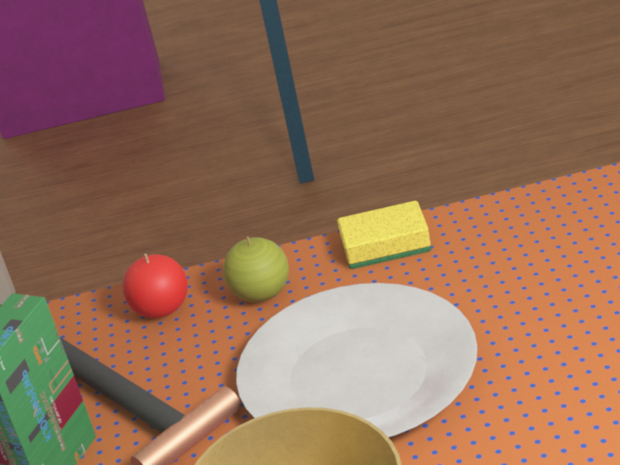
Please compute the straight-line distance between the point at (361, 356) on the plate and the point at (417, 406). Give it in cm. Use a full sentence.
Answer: The straight-line distance between the point at (361, 356) on the plate and the point at (417, 406) is 10 centimeters.
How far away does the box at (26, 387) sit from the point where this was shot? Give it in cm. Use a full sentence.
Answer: The range from the camera to the box at (26, 387) is 110.4 centimeters.
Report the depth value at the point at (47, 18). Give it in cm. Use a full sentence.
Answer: Along the camera's viewing axis, the point at (47, 18) is 343.4 centimeters out.
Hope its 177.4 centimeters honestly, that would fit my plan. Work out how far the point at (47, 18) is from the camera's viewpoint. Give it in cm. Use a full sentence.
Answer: In camera coordinates, the point at (47, 18) has a depth of 343.4 centimeters.
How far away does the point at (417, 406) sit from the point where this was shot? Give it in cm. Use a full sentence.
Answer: The camera sees the point at (417, 406) at a depth of 115.2 centimeters.
